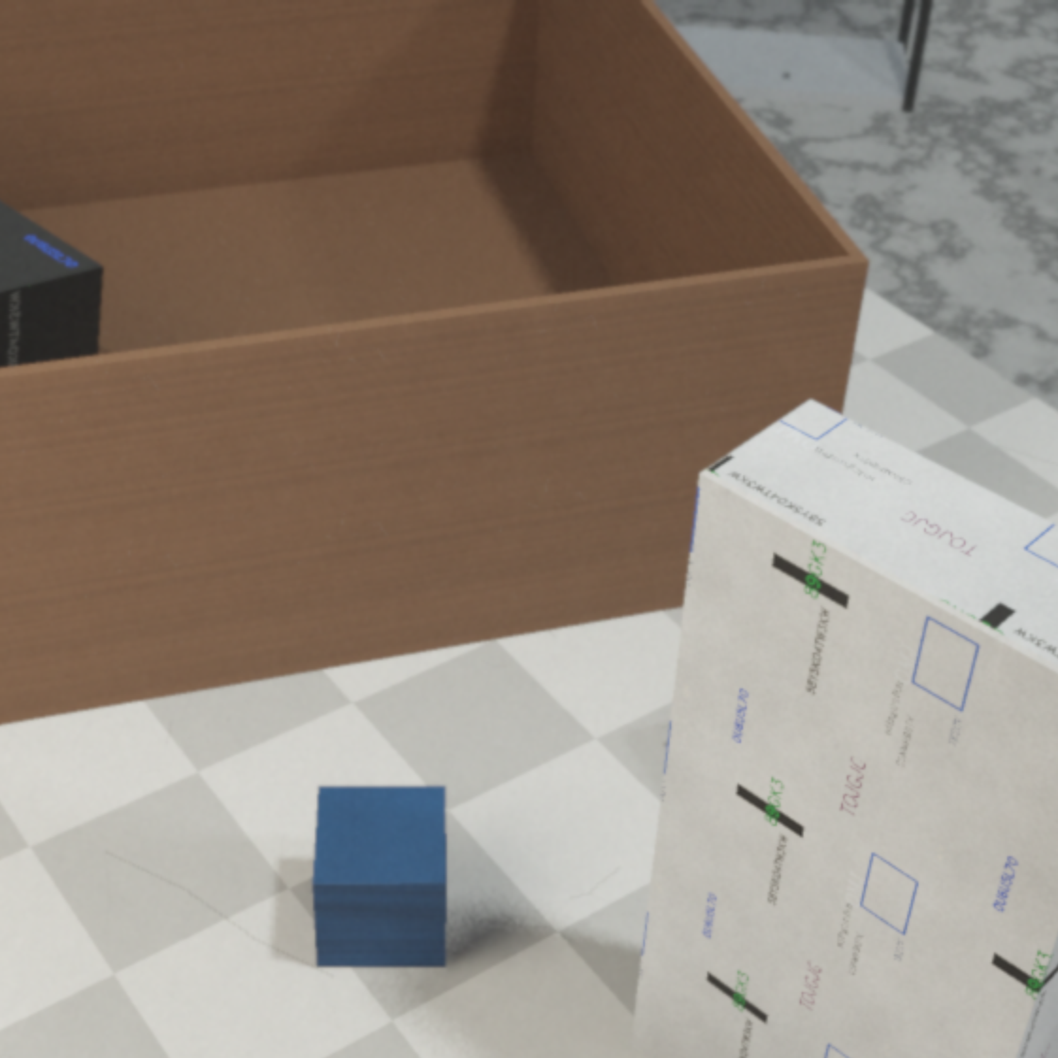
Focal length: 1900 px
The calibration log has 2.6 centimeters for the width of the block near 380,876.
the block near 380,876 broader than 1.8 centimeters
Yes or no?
yes
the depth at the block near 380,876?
37.5 centimeters
